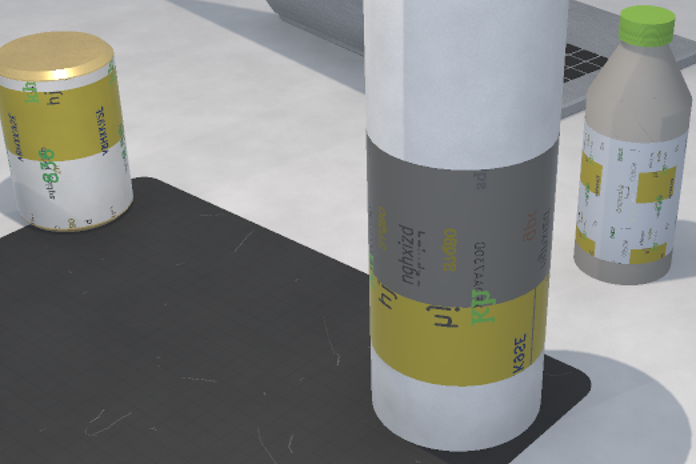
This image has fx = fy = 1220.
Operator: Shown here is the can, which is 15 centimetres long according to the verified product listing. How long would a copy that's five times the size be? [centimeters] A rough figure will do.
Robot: It works out to 75 centimetres.
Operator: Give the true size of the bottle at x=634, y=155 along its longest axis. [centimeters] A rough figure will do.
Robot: 20 centimetres end to end.
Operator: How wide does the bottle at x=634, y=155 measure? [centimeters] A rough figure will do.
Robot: 7 centimetres wide.
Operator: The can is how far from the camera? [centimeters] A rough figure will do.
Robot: The depth is 89 centimetres.
